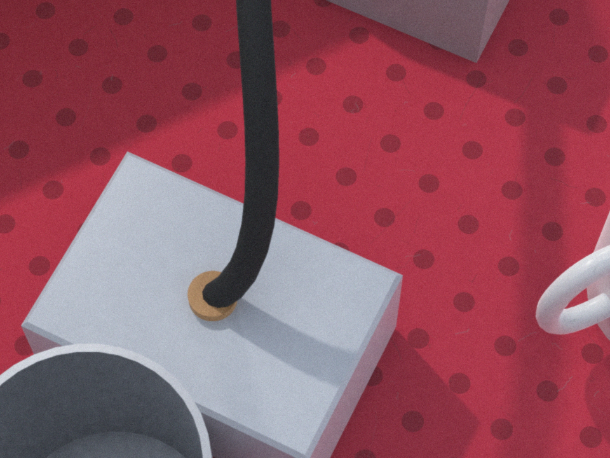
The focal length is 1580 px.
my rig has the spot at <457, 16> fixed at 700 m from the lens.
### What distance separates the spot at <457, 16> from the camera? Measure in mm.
700 m can't be right. It looks like about 700 mm.

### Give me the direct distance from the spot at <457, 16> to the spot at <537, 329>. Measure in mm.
About 143 mm.

